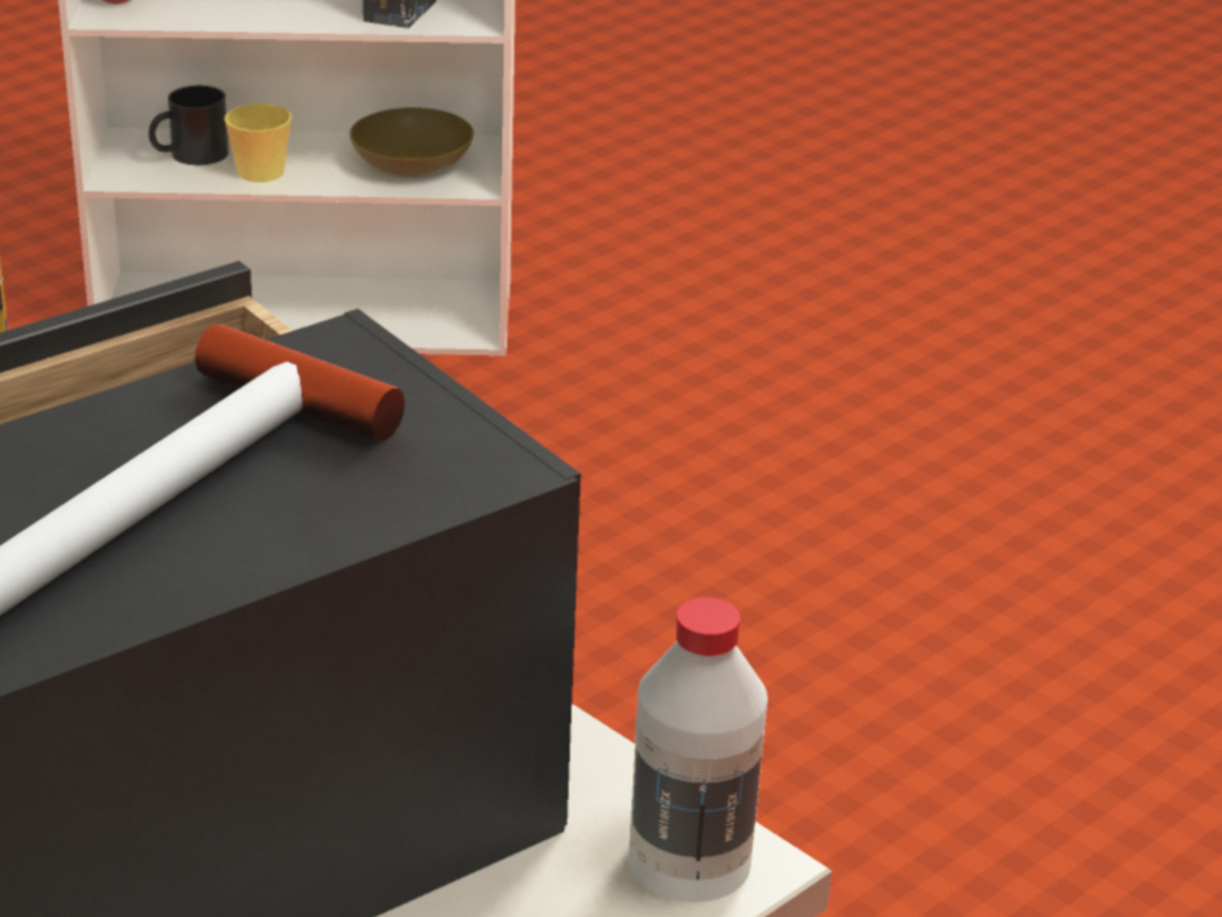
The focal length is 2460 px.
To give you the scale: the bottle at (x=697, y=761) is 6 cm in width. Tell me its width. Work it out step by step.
Real span = 6.0 cm (given)
No estimate is needed, so the answer is 6.0 cm.
